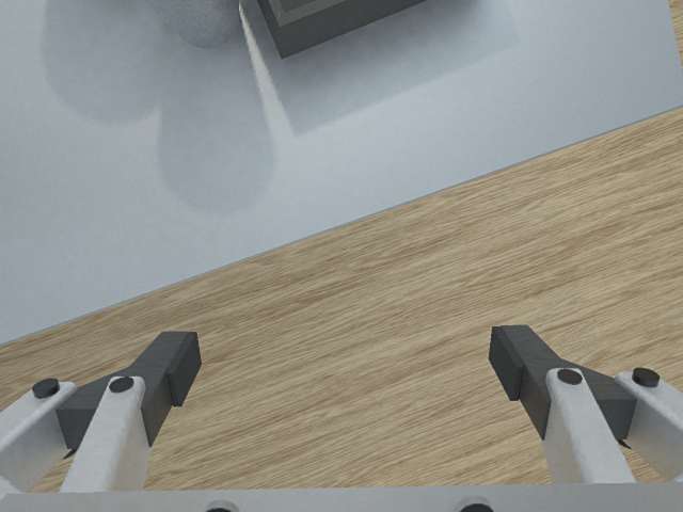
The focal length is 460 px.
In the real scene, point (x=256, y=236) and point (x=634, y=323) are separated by 41.5 in, point to point.
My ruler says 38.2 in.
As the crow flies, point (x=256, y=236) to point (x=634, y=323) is 38.2 in.
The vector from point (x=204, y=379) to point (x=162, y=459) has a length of 7.2 in.
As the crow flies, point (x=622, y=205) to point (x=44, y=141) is 39.6 in.
